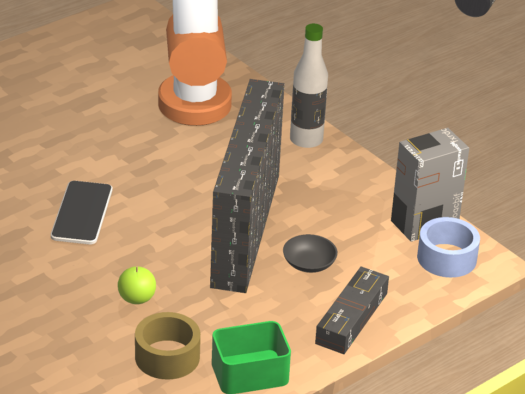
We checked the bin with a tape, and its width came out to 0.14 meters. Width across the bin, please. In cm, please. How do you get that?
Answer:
True size ≈ 14.0 cm (from the question)
There's nothing to calculate: the width is 14.0 cm.
